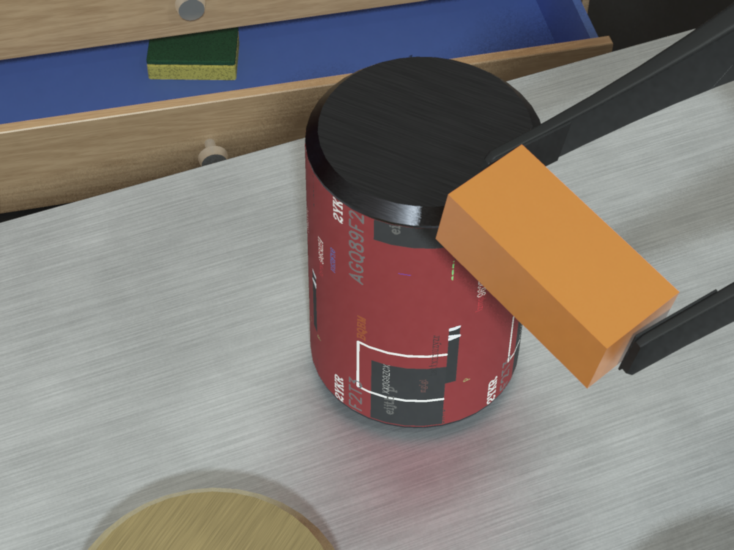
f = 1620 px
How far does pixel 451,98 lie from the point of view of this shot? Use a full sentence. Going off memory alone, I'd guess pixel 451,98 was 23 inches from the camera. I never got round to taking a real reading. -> The depth of pixel 451,98 is 20 inches.
